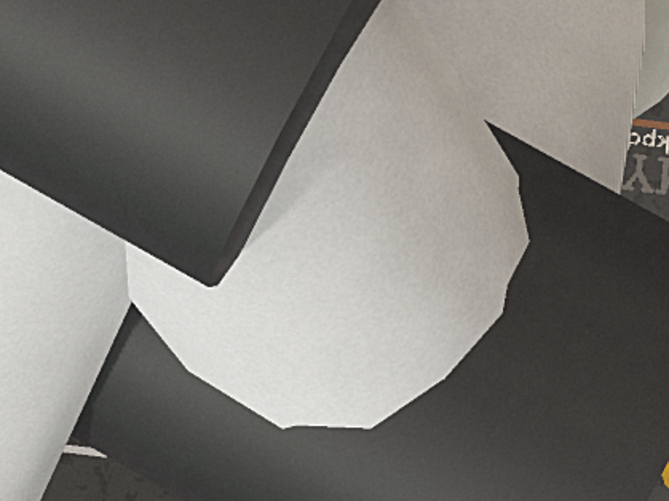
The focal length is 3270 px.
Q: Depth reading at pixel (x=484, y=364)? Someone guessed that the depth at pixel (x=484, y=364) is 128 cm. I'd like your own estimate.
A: 42.8 cm
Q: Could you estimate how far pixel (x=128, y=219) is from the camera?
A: 36.9 cm
